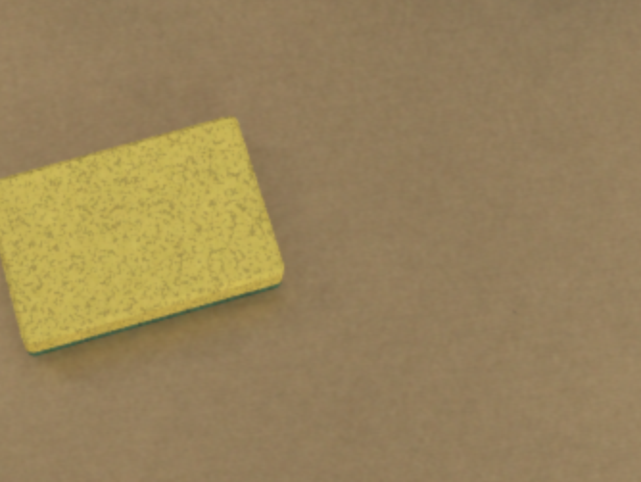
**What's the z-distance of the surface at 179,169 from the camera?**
About 735 mm

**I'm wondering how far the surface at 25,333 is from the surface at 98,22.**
About 155 mm

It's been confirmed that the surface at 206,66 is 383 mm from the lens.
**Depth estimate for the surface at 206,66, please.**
383 mm

